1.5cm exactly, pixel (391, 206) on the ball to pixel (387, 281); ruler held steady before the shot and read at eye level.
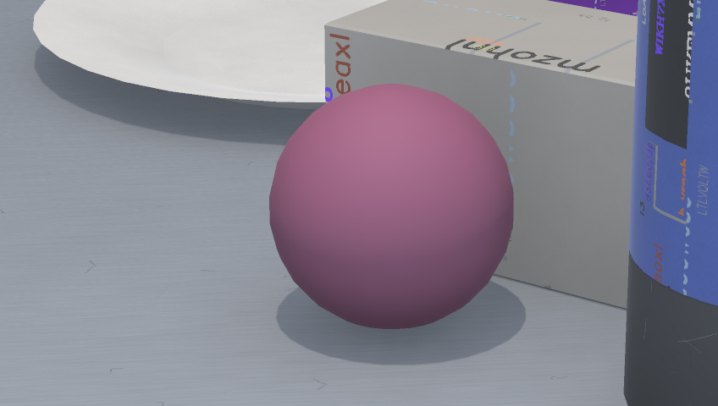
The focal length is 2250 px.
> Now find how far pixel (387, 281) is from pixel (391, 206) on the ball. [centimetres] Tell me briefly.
Based on your figure, 1.5cm.
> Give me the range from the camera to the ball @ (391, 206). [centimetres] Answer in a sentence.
It's 42.3cm away.
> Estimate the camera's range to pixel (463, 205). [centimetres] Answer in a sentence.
The camera is 42.7cm from pixel (463, 205).
